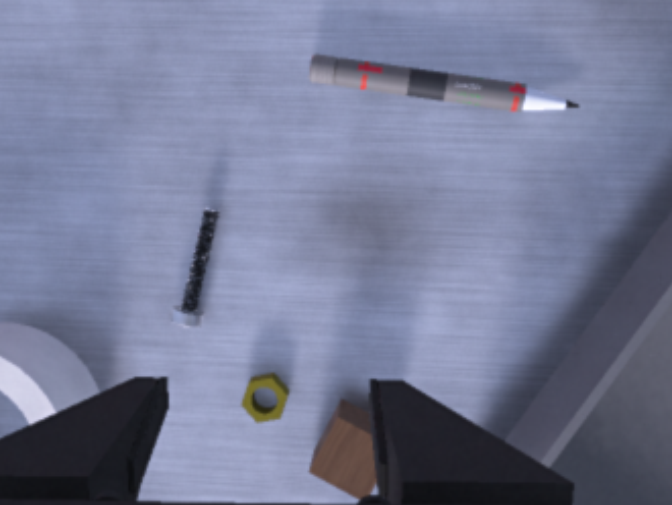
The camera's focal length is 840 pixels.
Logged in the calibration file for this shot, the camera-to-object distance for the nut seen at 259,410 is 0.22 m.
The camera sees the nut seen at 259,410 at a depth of 0.22 m.
